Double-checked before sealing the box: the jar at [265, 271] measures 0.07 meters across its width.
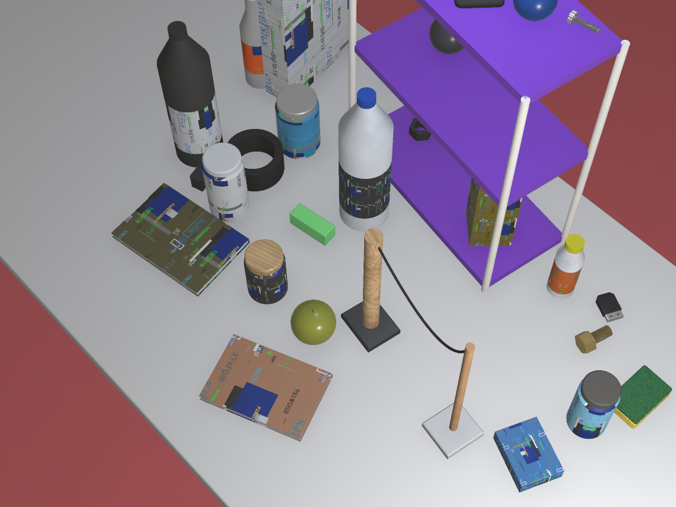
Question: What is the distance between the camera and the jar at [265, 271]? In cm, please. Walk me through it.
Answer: Physical size = 7.0 cm (from the question)
Edges: (245, 273), (286, 269)
Apparent size = √((286 - 245)² + (273 - 269)²) = 41 px
Focal length ≈ 1060 px
Distance = focal length · physical size / apparent size = 1060 · 7.0 / 41 = 181.0 cm
